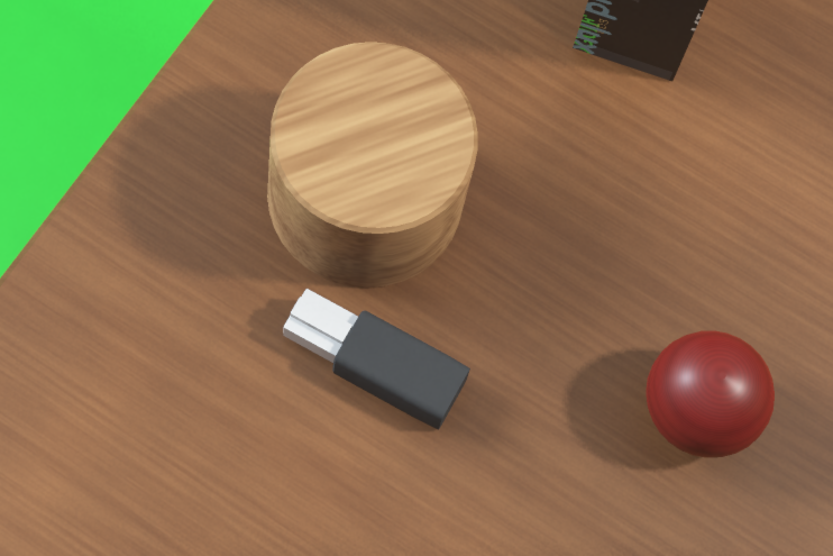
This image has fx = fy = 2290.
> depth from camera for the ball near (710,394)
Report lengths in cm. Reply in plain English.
54 cm or so.
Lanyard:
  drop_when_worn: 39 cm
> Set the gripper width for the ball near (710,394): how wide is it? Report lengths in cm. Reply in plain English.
I'd say 3 cm.
